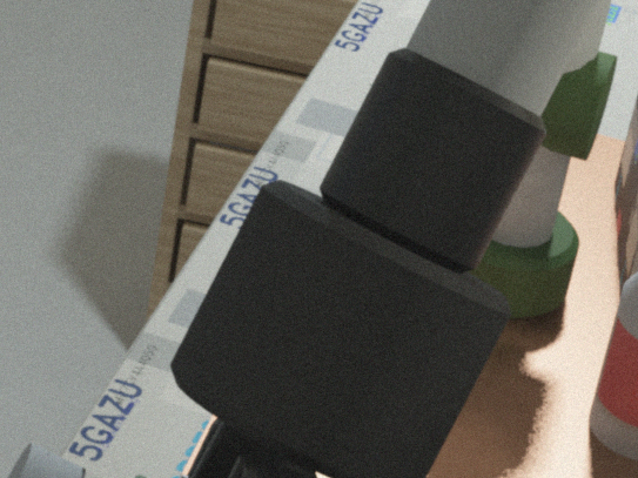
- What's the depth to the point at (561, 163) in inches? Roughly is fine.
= 47
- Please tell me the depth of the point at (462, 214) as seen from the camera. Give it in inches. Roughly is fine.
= 26
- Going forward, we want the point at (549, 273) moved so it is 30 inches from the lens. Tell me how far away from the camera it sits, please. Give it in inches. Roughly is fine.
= 48
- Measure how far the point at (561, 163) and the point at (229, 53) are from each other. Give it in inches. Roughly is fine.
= 46
